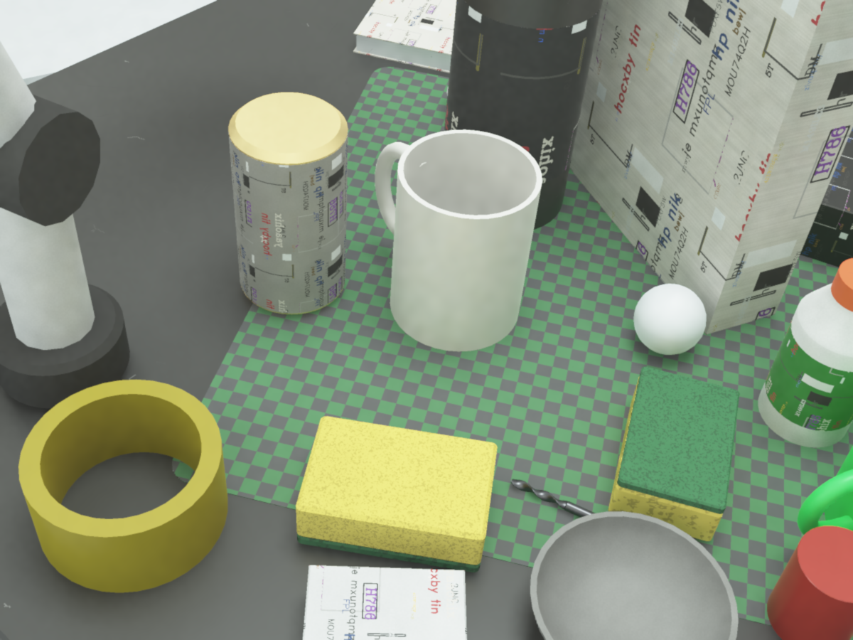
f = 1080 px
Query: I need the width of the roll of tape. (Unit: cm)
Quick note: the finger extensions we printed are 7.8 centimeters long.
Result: ~9.1 centimeters
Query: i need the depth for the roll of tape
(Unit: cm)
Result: ~56.7 centimeters
